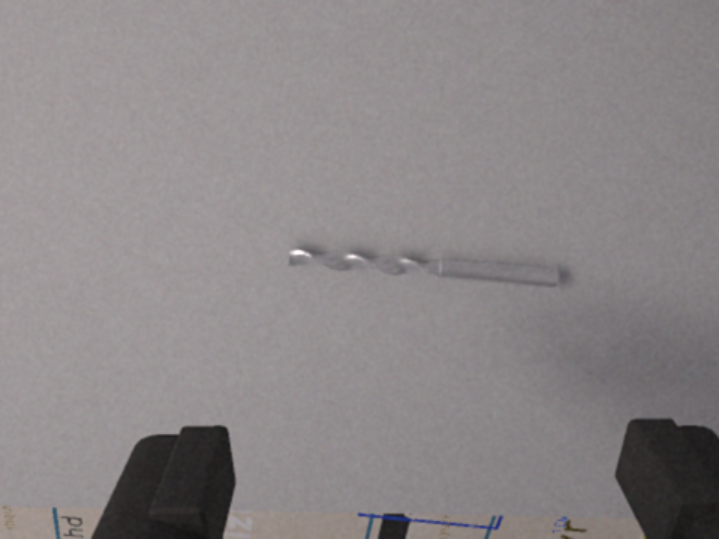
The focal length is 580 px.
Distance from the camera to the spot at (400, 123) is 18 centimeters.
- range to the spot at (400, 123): 18 centimeters
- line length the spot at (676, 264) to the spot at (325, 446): 15 centimeters
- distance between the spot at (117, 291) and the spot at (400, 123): 12 centimeters
